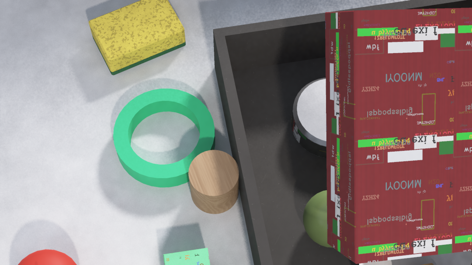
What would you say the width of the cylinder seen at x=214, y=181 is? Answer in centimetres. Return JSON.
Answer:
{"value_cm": 4.8}
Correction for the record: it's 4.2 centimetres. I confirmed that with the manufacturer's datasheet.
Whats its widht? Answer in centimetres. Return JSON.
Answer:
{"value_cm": 4.2}
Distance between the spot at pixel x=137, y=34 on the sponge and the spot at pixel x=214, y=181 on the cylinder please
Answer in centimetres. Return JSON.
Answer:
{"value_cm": 18}
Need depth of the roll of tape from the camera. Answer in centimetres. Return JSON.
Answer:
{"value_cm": 71.6}
